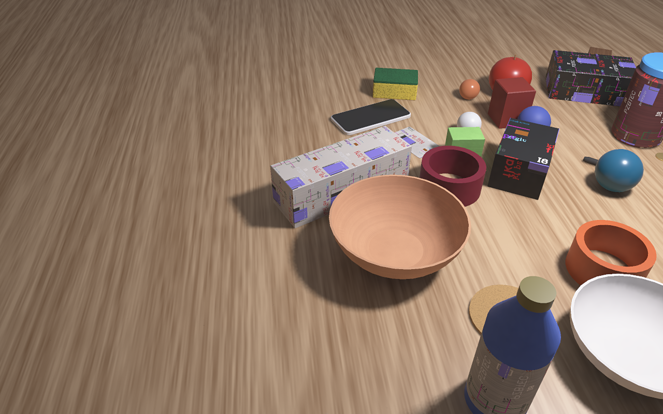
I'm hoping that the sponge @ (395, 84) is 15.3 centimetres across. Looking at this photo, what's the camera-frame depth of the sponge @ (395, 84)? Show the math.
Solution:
Real span ≈ 8.5 cm
Edge pixels: (373, 82), (417, 85)
Apparent span = √((417 − 373)² + (85 − 82)²) = 44 px
Focal length ≈ 530 px
Depth = focal length × real span ÷ apparent span = 530 × 8.5 ÷ 44 = 102.4 cm
